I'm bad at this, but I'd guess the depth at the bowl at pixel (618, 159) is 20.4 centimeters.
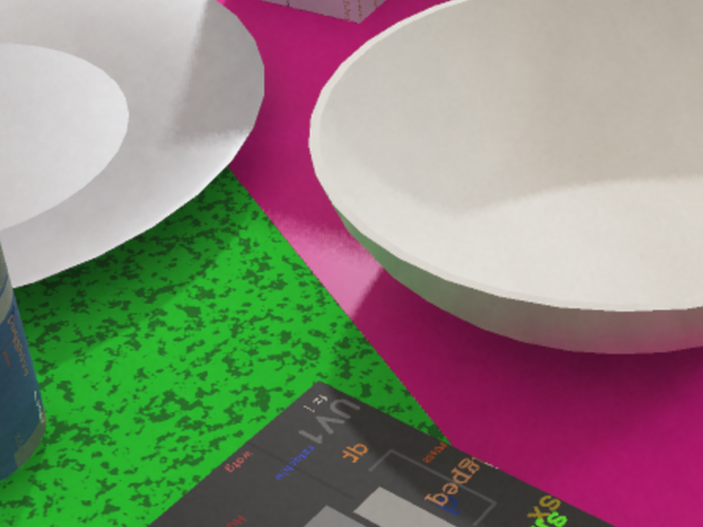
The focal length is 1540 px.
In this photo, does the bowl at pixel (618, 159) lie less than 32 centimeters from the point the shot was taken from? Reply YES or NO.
NO

